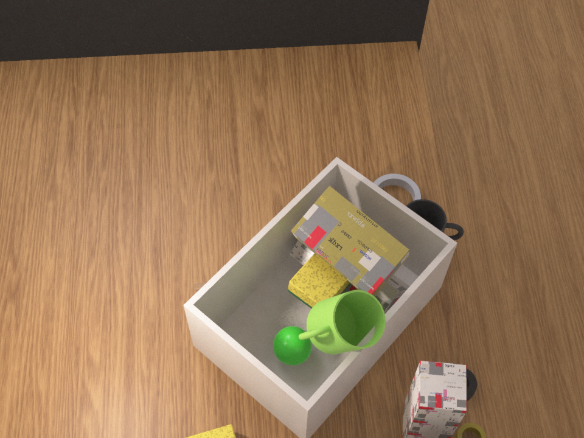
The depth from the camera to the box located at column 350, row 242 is 1.38 metres.
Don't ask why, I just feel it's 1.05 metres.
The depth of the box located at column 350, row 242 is 1.38 metres.
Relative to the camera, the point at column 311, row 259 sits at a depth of 1.43 metres.
